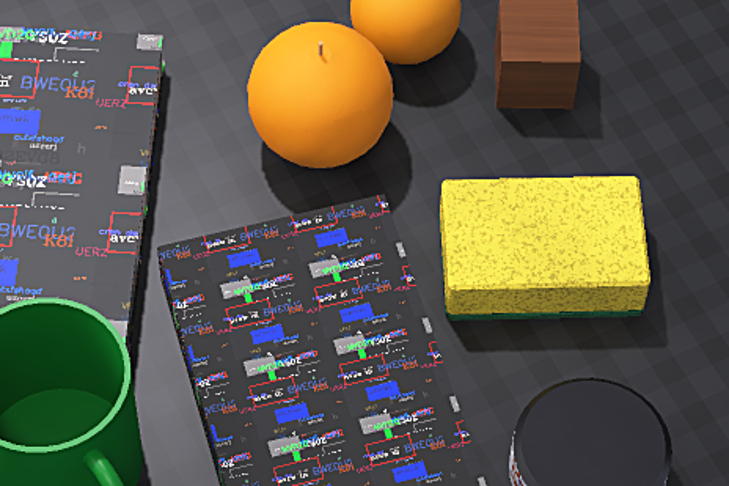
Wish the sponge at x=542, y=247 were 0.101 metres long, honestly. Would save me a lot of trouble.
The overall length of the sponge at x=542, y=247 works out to 0.113 metres.
